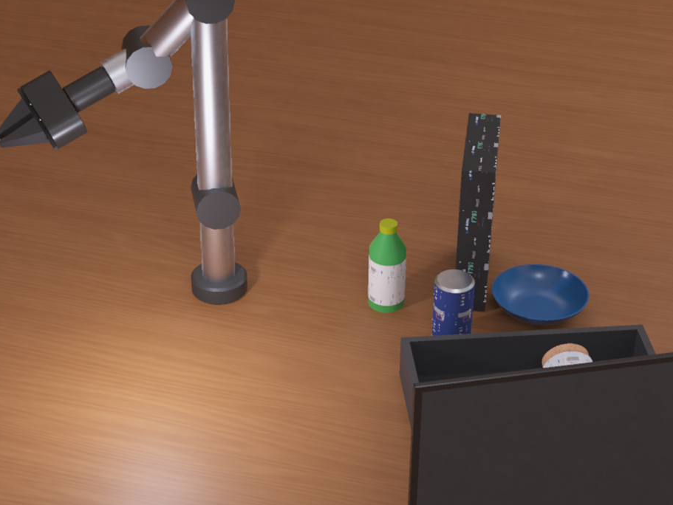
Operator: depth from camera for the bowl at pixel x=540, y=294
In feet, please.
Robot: 8.6 feet.
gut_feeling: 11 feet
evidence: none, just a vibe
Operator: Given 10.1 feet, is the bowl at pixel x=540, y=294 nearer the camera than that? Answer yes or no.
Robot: Yes.
